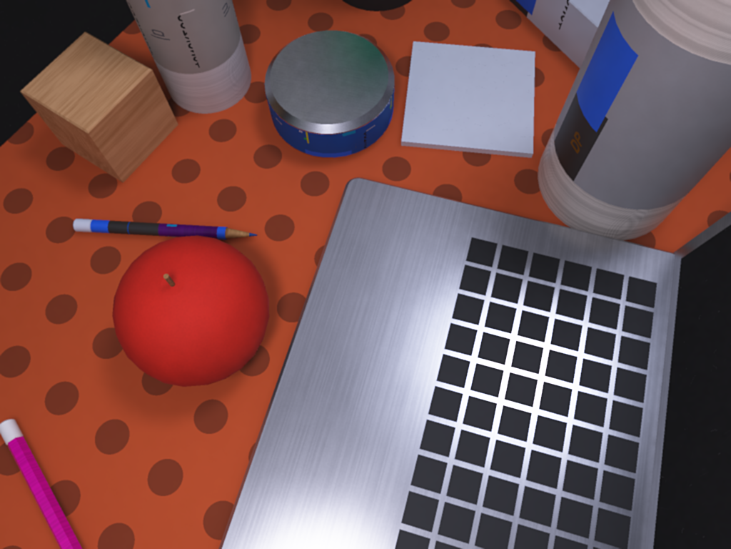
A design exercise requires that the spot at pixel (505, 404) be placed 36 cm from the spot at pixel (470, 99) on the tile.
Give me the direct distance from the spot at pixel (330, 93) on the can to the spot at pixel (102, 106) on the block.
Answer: 14 cm
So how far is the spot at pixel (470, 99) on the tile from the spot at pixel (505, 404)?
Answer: 21 cm
